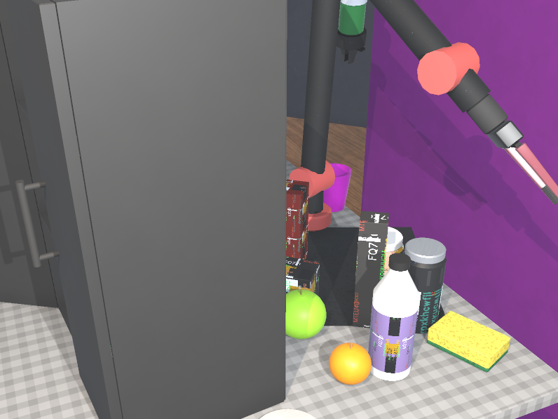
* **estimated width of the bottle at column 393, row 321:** 6.4cm
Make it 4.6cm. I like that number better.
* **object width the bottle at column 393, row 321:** 6.4cm
